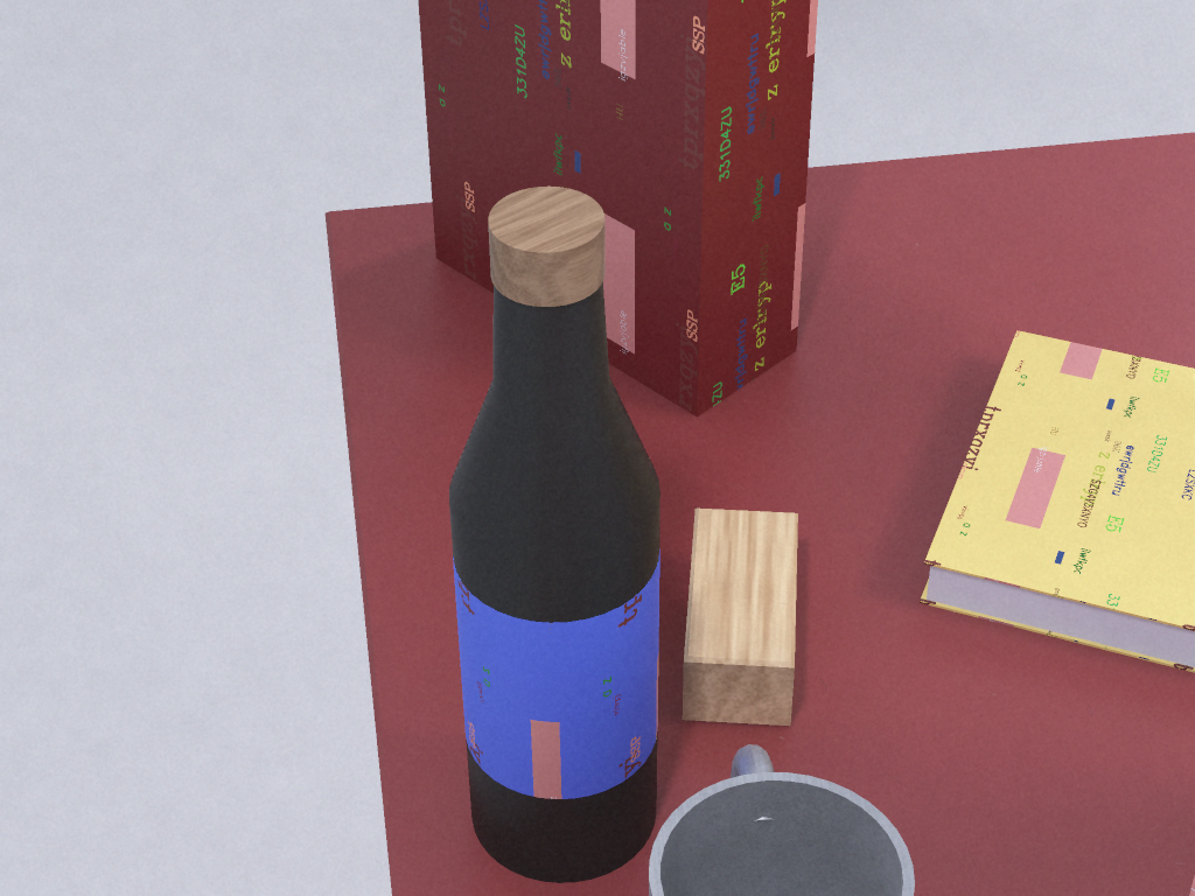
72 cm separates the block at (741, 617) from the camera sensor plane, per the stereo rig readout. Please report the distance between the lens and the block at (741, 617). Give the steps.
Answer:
Depth ≈ 72.0 cm (from the question)
No estimate is needed, so the answer is 72.0 cm.
